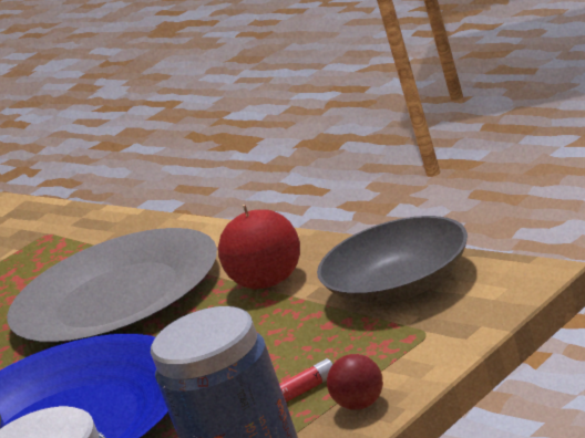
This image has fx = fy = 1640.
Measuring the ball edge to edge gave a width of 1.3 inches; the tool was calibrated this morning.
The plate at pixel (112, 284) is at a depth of 50.1 inches.
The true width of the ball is 1.3 inches.
